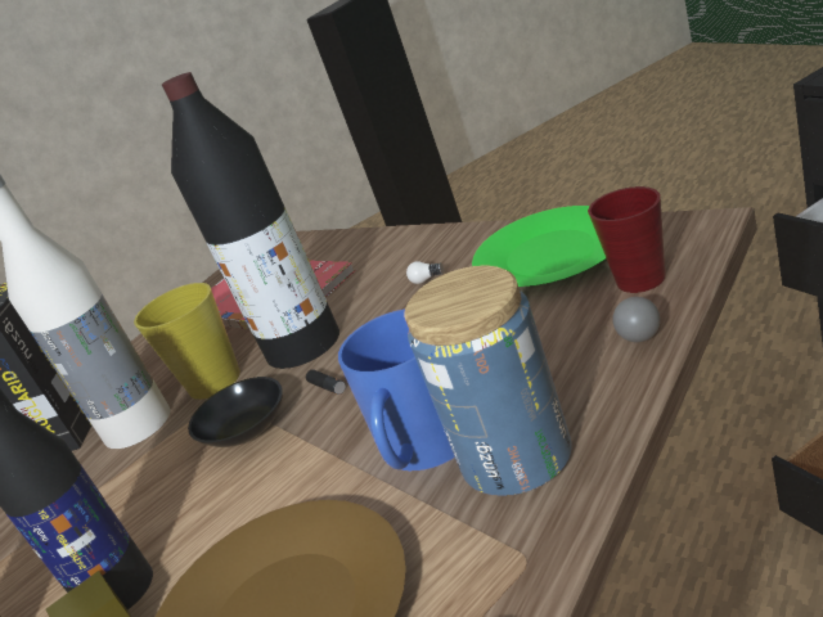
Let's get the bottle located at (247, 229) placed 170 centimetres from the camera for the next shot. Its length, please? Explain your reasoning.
Distance: about 82.3 cm
Edge pixels: (173, 77), (314, 359)
Size in the image = sqrt((314 - 173)^2 + (359 - 77)^2) = 315 px
Focal length: about 830 px
Physical size = distance * size in the image / focal length = 82.3 * 315 / 830 = 31.2 cm
